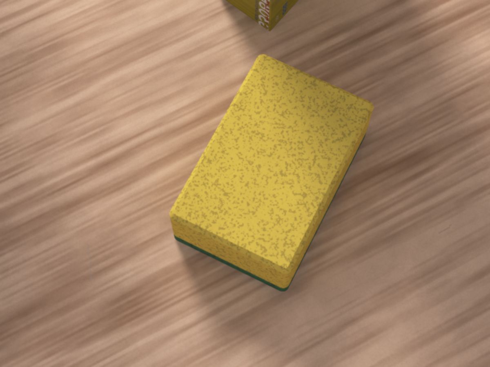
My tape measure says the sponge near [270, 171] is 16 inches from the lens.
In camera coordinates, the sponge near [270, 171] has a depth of 16 inches.
